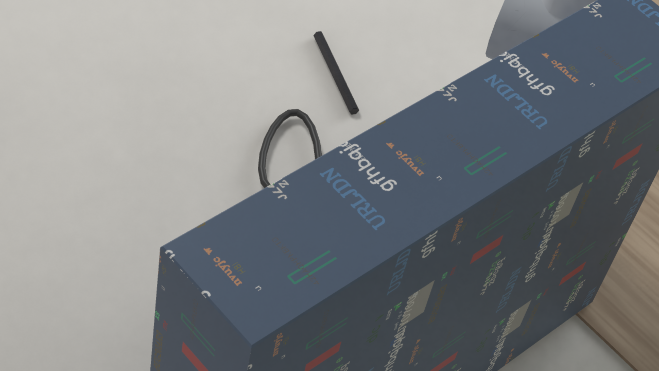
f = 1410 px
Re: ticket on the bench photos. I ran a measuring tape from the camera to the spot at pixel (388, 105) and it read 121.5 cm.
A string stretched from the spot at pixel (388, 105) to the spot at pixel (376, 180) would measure 43.6 cm.
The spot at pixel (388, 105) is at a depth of 121.5 cm.
